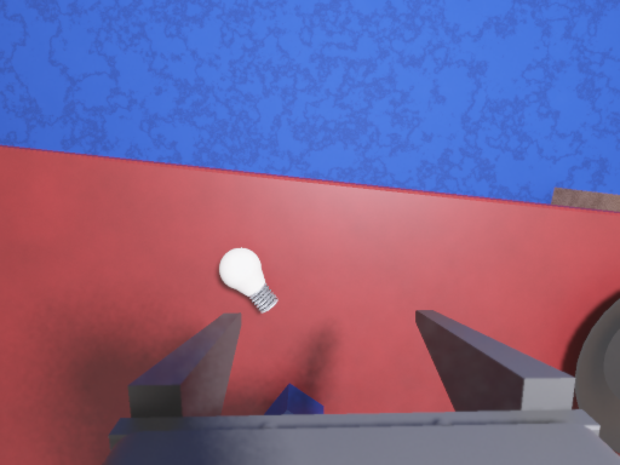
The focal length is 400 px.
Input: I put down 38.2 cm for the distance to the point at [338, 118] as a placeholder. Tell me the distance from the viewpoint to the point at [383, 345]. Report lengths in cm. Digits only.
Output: 32
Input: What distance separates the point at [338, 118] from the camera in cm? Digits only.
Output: 89.7
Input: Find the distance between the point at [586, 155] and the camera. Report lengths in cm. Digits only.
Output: 91.4
